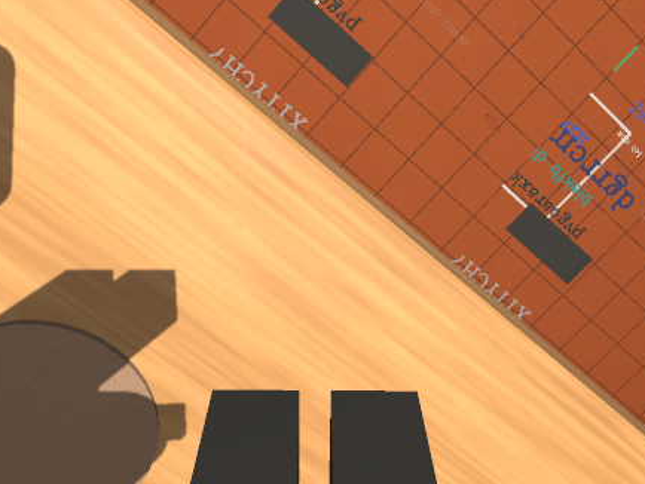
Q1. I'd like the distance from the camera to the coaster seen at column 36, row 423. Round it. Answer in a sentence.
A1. The camera is 14 in from the coaster seen at column 36, row 423.

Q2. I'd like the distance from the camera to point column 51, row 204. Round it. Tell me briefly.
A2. 13 in from the camera.

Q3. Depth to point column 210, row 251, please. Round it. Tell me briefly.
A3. About 14 in from the camera.

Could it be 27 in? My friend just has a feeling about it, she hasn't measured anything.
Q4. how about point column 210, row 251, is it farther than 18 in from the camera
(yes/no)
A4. No

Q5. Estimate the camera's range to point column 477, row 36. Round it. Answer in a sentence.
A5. It's roughly 38 in from the lens.

